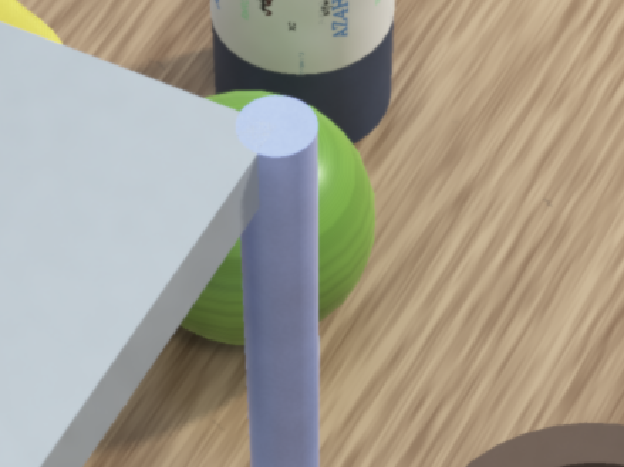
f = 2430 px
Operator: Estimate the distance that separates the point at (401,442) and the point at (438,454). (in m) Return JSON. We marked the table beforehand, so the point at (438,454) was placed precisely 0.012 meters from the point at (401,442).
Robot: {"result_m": 0.012}
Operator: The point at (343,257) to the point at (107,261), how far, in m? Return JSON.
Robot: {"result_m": 0.285}
